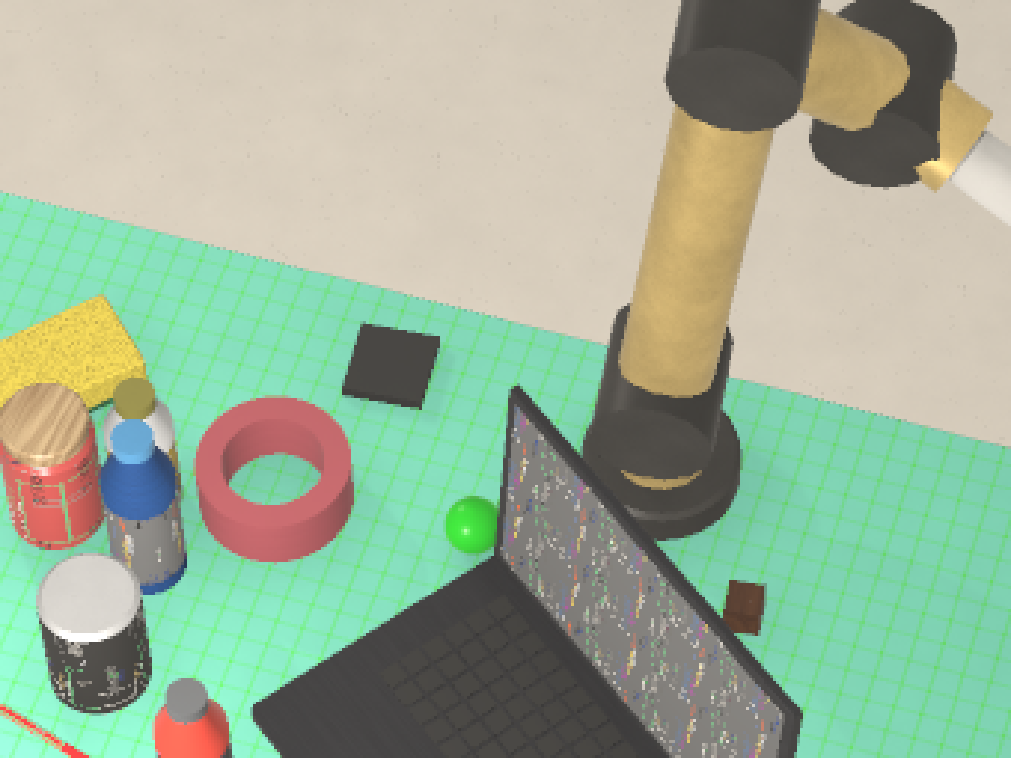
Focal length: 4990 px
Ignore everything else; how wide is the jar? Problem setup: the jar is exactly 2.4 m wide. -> 2.4 m can't be right. It looks like about 0.07 m.
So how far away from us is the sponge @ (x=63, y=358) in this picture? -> Approximately 3.74 m
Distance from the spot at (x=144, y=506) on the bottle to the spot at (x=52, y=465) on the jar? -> Approximately 0.08 m
